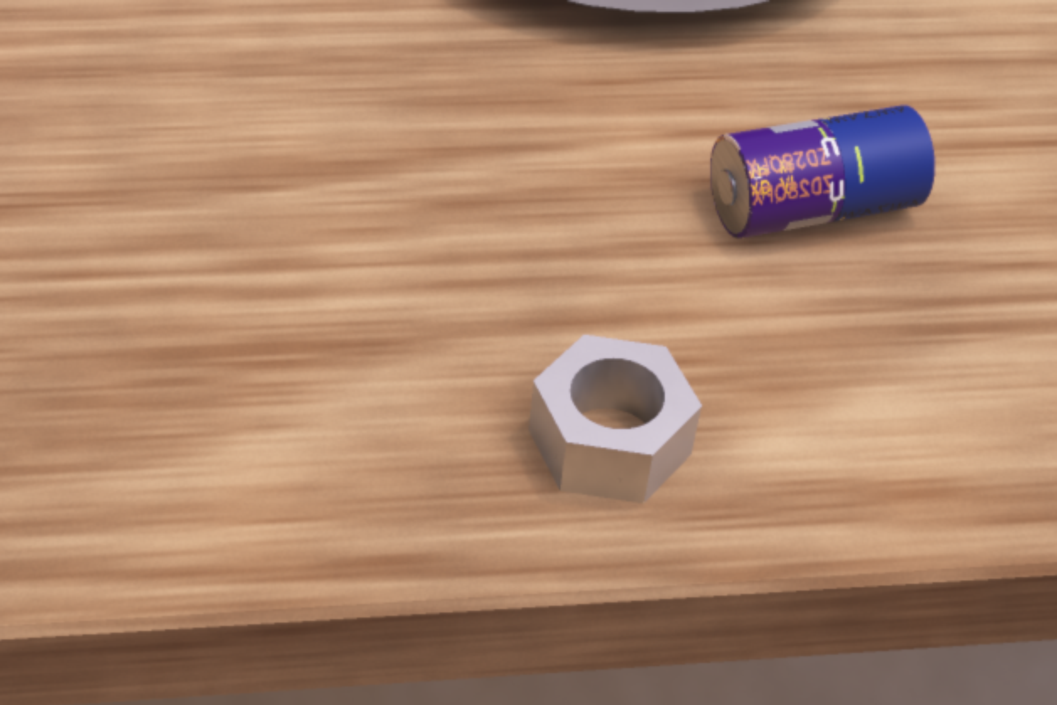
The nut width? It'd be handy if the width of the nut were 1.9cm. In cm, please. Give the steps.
Distance: about 38.6 cm
Edge pixels: (530, 406), (695, 431)
Size in pixels = sqrt((695 - 530)^2 + (431 - 406)^2) = 167 px
Focal length: about 1770 px
Physical size = distance * size in pixels / focal length = 38.6 * 167 / 1770 = 3.6 cm
